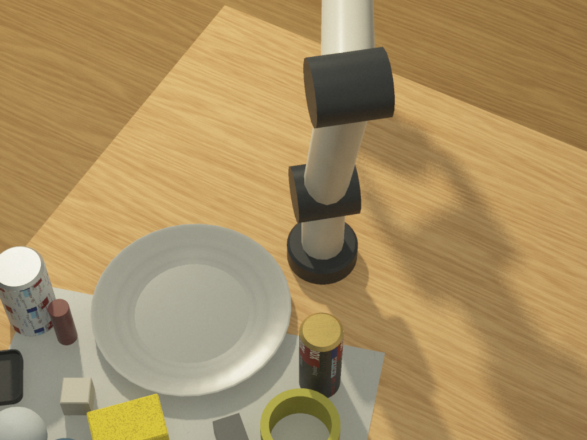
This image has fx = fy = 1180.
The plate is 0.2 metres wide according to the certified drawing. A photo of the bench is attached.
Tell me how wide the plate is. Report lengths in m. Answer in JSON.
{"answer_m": 0.2}
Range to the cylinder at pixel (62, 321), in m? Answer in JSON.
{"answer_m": 1.14}
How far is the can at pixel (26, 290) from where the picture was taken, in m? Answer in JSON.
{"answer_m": 1.11}
